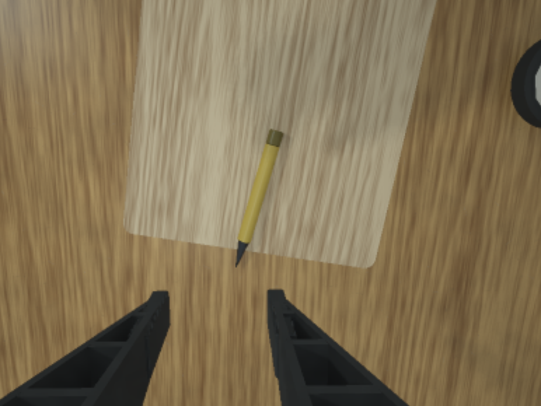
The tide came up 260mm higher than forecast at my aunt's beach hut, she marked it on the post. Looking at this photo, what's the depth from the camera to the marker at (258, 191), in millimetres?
351mm
